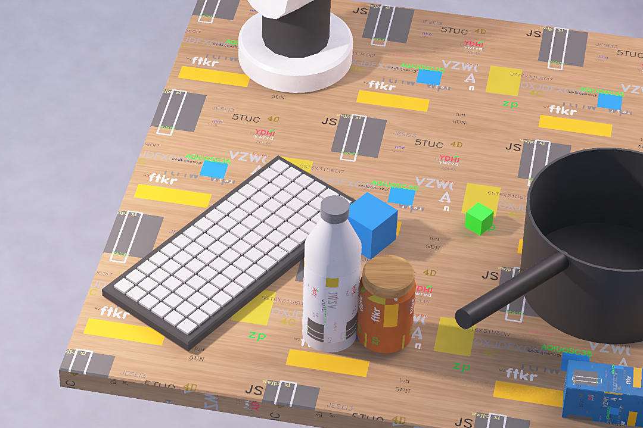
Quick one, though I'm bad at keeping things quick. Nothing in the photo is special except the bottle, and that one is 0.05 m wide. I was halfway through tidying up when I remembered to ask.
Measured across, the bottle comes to 0.05 m.
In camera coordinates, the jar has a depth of 1.88 m.
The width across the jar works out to 0.05 m.
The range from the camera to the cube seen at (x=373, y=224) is 1.99 m.
